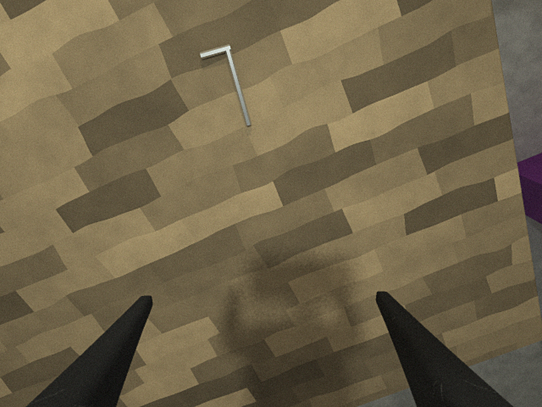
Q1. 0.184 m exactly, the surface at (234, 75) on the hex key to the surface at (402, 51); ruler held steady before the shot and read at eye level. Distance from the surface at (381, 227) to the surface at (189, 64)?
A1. 0.305 m

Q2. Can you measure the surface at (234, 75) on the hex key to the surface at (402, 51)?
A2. 0.184 m

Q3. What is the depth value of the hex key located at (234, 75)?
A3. 0.384 m

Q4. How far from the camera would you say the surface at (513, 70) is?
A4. 1.497 m

